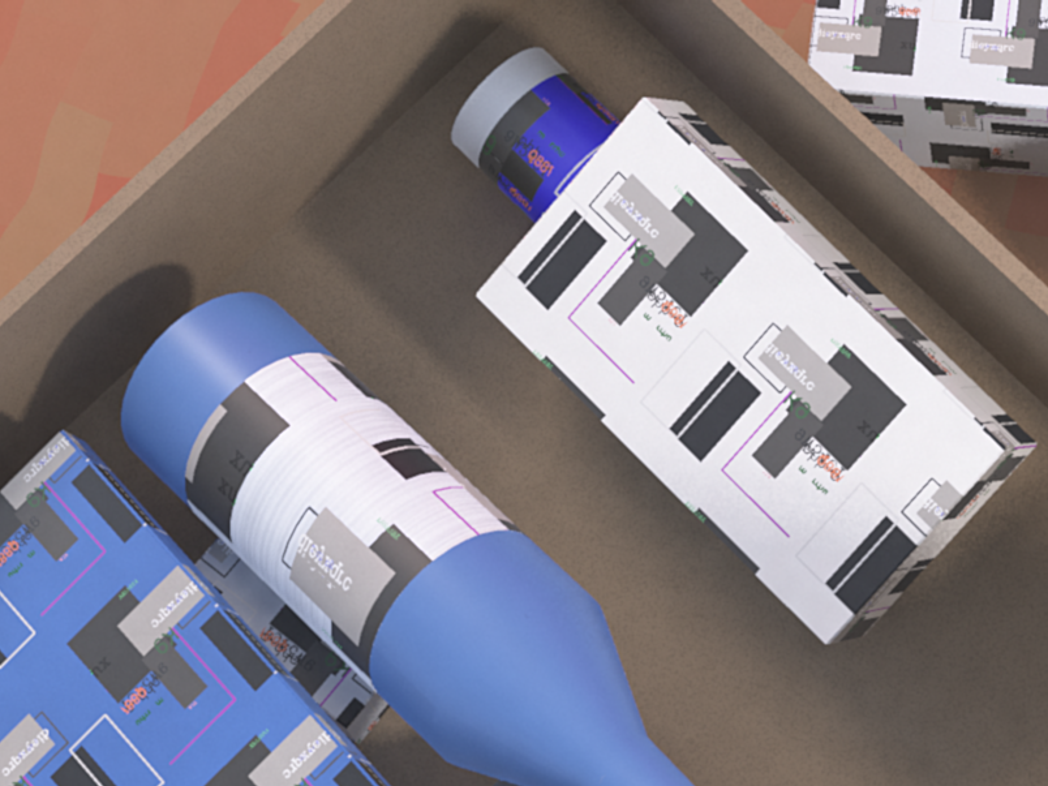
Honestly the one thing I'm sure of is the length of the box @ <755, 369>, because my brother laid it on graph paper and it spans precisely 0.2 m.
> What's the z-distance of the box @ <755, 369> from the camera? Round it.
1.7 m
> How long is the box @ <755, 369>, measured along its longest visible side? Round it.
0.2 m
